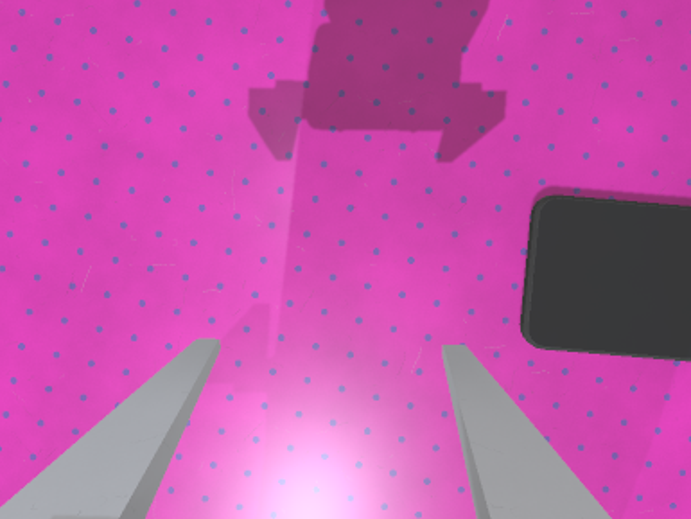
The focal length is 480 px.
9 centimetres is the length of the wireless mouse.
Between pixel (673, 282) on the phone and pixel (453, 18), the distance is 17.2 centimetres.
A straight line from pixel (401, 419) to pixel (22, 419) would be 19.6 centimetres long.
